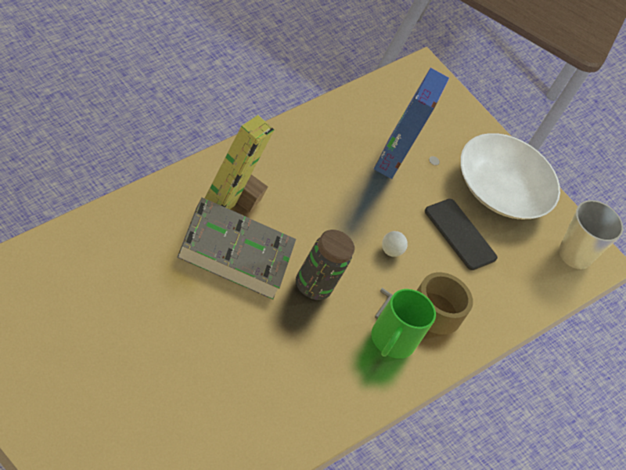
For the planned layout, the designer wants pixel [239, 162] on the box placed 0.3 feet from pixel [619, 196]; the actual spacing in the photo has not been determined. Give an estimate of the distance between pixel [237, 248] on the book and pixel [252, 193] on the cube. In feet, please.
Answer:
0.4 feet
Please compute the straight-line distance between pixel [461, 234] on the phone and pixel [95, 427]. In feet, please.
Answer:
2.7 feet
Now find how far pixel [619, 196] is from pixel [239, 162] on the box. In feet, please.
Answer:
6.2 feet
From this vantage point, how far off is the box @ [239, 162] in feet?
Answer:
11.8 feet
